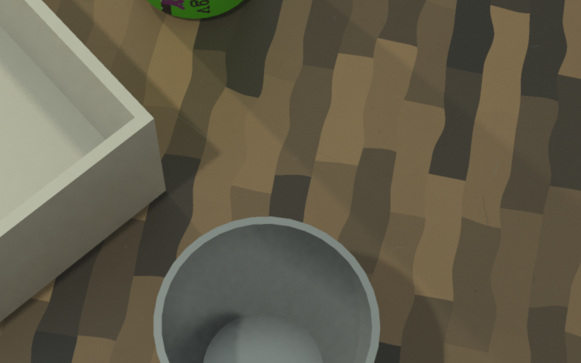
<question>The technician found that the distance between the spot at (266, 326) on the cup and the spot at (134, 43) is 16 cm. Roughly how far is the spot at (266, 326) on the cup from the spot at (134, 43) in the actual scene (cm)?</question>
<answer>16 cm.</answer>
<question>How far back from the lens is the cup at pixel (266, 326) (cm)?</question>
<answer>48.8 cm.</answer>
